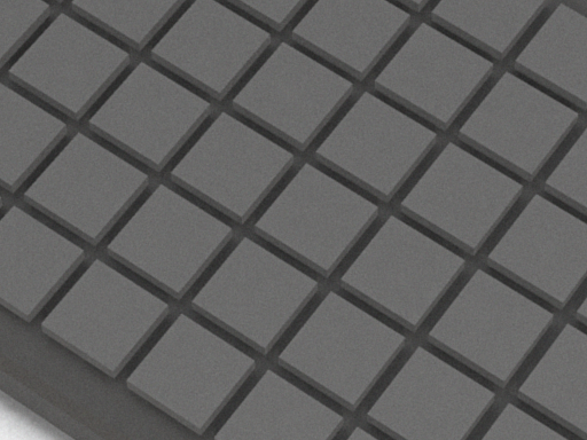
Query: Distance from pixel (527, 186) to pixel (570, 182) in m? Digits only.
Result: 0.008
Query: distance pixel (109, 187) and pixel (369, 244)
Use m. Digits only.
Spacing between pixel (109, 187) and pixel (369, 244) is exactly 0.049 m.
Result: 0.049
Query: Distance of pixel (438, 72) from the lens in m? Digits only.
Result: 0.485
